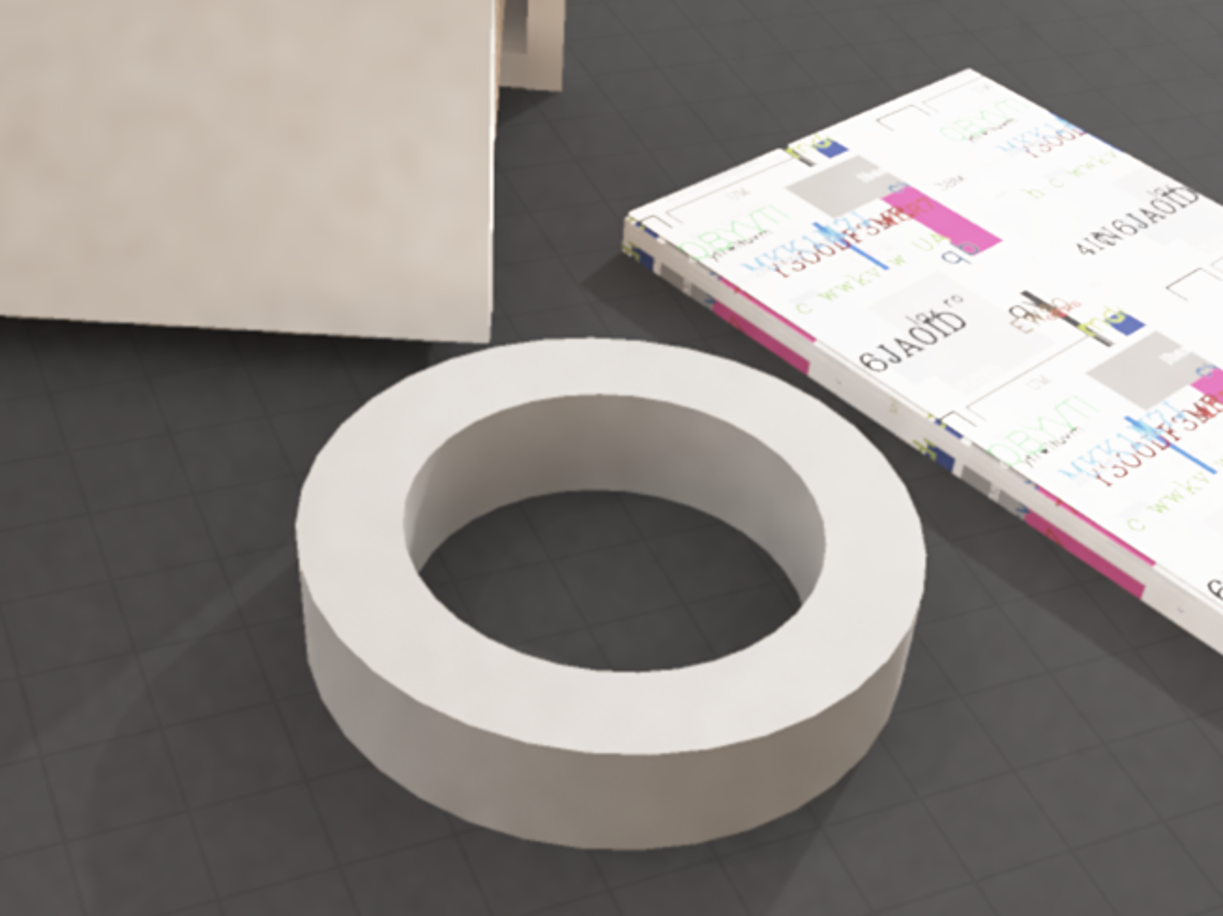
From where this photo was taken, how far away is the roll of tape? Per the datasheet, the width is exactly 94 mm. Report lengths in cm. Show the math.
Physical size ≈ 9.4 cm (as stated)
Endpoints: (302, 594), (920, 594)
Size in the image = 920 − 302 = 618 px
Focal length ≈ 1830 px
Distance = focal length × physical size ÷ size in the image = 1830 × 9.4 ÷ 618 = 27.8 cm
